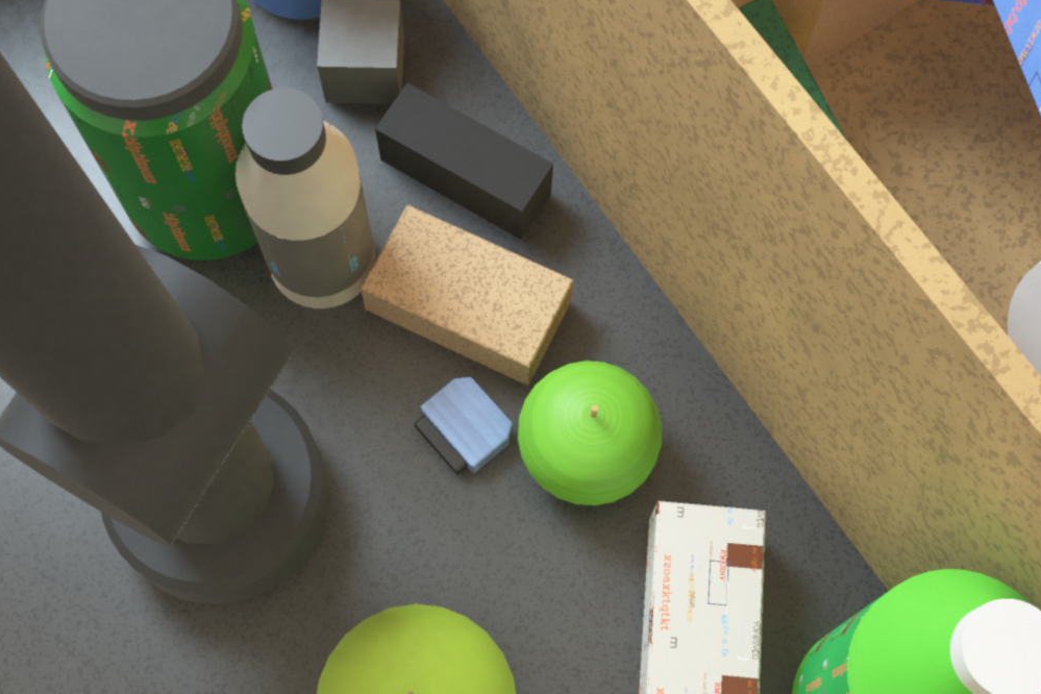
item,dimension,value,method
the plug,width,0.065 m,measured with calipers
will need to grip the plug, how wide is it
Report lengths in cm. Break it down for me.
True size: about 6.5 cm (given)
There's nothing to calculate: the width is 6.5 cm.
